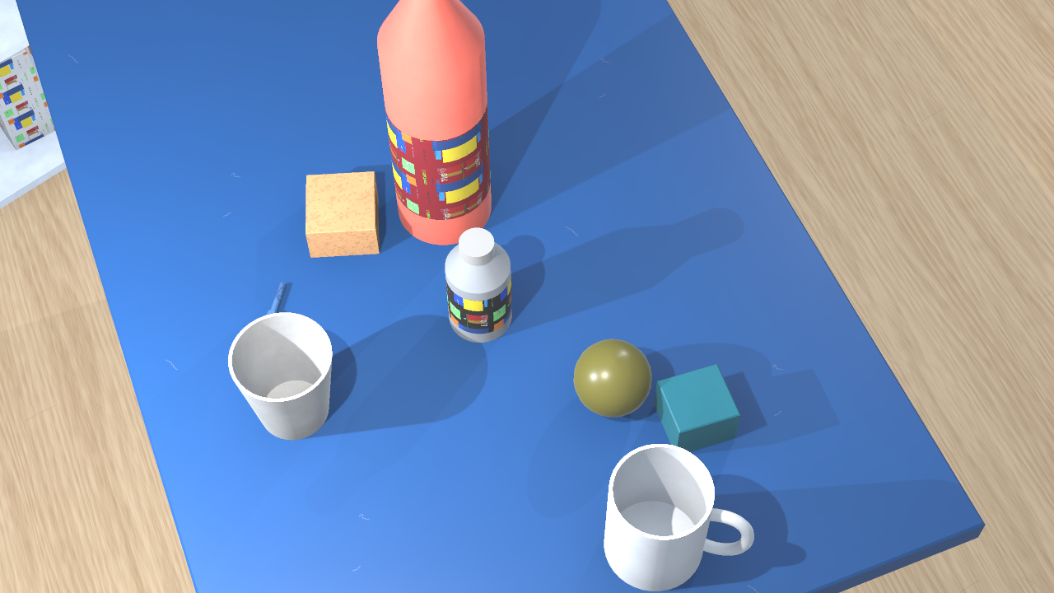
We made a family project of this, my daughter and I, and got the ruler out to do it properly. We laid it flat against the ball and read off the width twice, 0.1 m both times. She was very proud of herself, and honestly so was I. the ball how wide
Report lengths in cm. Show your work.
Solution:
Real span = 10.0 cm (given)
No estimate is needed, so the answer is 10.0 cm.
